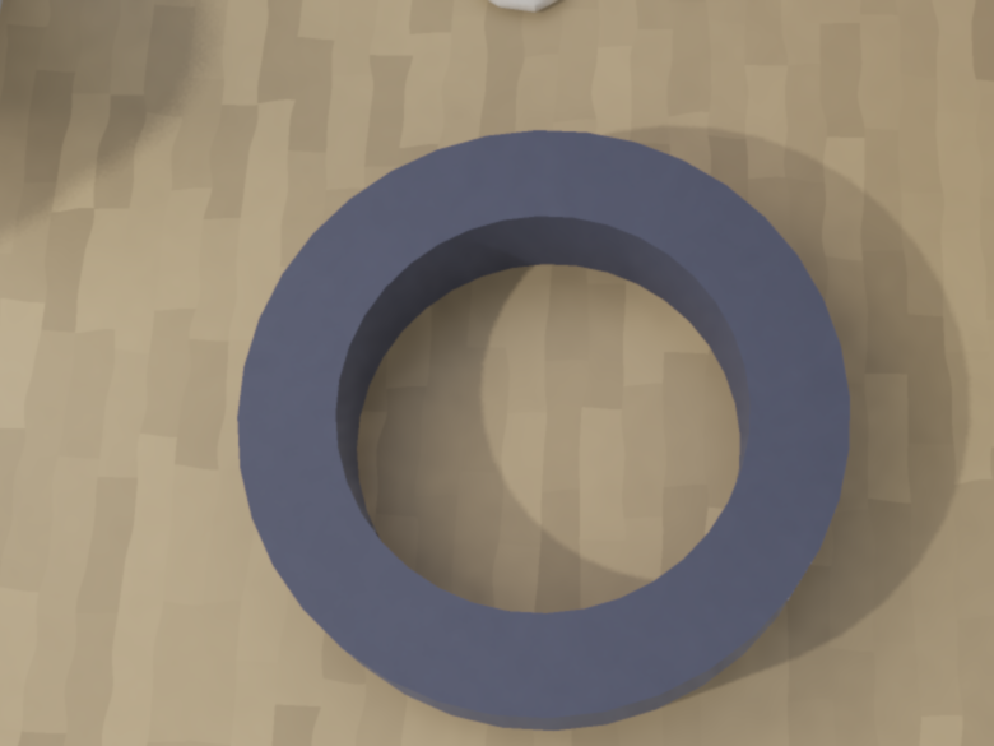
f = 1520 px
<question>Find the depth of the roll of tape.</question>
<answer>approximately 294 mm</answer>
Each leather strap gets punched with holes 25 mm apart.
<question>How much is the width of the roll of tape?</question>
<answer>approximately 112 mm</answer>
